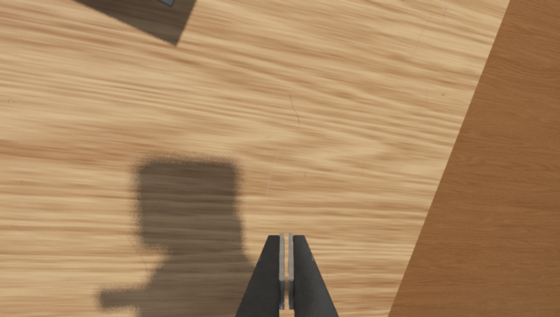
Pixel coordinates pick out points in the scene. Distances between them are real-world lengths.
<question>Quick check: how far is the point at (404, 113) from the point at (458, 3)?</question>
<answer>6 cm</answer>
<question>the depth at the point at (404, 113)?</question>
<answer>27 cm</answer>
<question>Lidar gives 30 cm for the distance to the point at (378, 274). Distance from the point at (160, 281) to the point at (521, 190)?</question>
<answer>116 cm</answer>
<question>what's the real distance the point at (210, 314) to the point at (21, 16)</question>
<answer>17 cm</answer>
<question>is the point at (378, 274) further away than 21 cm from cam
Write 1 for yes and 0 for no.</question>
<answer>1</answer>
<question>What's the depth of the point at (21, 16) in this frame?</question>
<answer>18 cm</answer>
